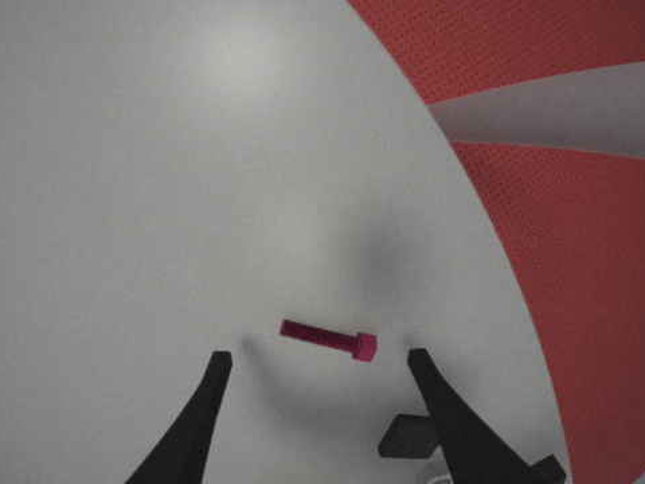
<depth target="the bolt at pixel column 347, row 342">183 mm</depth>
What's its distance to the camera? 183 mm
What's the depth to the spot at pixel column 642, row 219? 1105 mm
